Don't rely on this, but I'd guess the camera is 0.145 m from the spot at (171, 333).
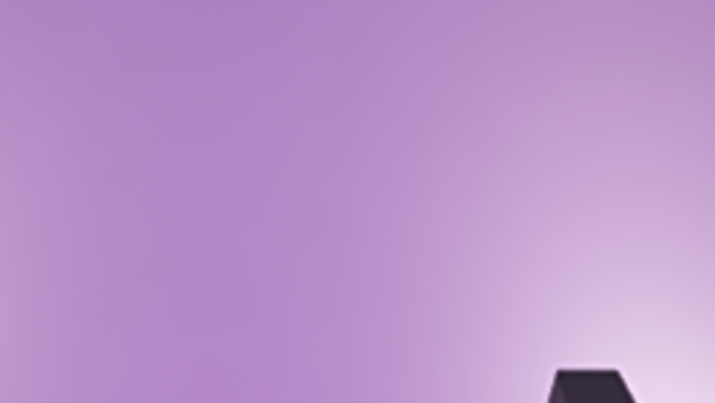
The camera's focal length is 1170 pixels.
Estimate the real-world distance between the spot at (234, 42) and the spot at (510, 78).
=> 0.043 m.
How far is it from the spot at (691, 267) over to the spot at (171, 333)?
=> 0.093 m.
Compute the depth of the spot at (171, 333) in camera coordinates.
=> 0.212 m.
